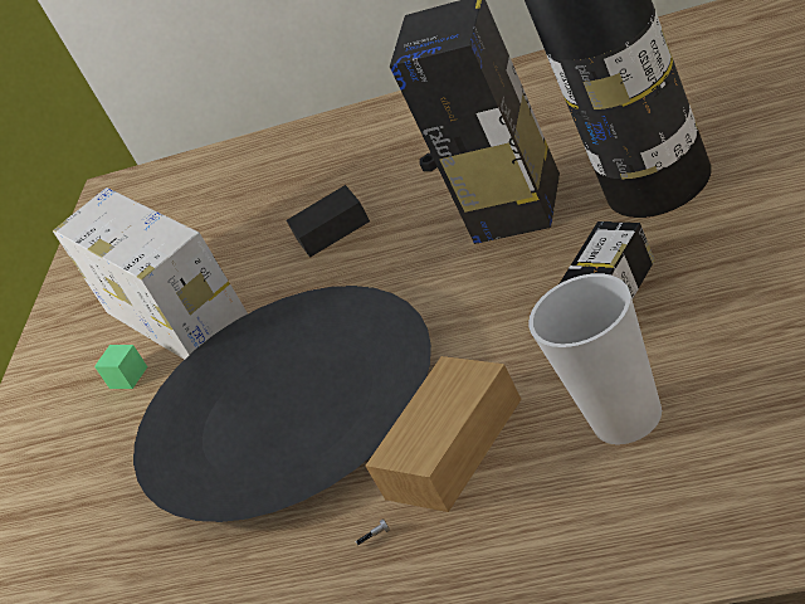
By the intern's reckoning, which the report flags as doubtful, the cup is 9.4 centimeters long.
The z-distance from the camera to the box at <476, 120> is 134.4 centimeters.
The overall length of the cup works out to 11.8 centimeters.
